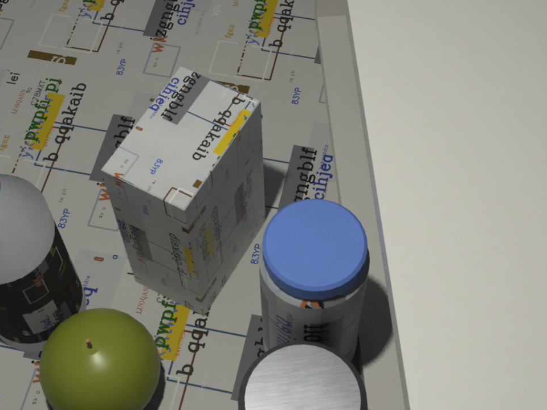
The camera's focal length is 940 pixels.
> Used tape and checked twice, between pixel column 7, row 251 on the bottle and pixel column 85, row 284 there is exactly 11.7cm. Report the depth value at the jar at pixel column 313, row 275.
43.3cm.
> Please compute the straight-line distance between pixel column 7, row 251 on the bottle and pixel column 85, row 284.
11.7cm.
